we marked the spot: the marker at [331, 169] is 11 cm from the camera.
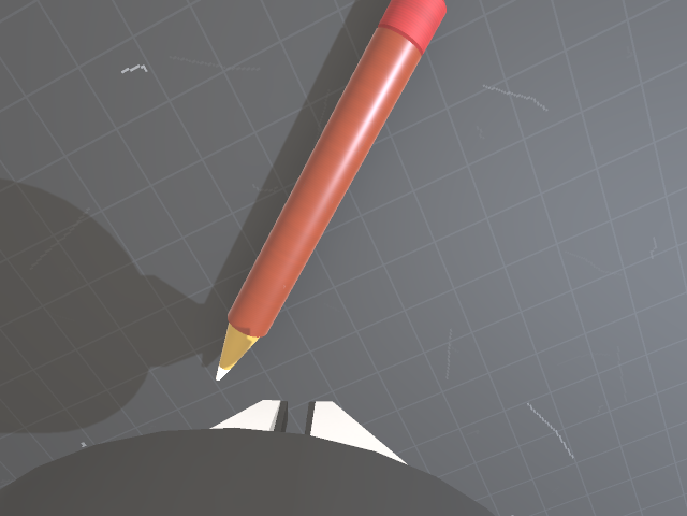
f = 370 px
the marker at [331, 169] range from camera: 11 cm
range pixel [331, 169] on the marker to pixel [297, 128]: 2.2 cm
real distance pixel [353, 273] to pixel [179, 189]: 6.6 cm
